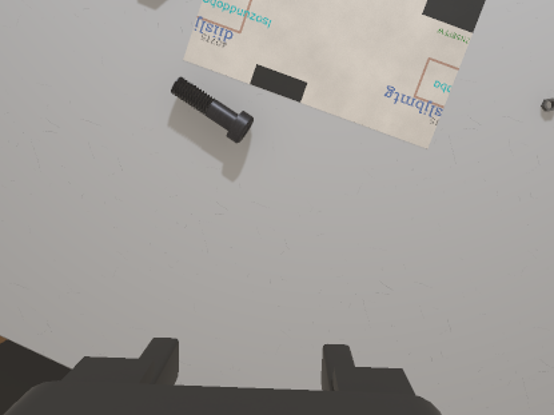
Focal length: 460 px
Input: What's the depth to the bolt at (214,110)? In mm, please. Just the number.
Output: 356
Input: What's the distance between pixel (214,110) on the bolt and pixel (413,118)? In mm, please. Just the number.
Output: 158
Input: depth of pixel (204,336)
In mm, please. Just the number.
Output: 399
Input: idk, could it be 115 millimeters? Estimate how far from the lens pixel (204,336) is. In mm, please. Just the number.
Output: 399
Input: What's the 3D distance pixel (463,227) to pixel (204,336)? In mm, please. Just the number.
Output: 237
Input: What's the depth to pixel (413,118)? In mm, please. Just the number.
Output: 369
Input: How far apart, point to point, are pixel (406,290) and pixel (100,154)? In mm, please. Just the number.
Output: 278
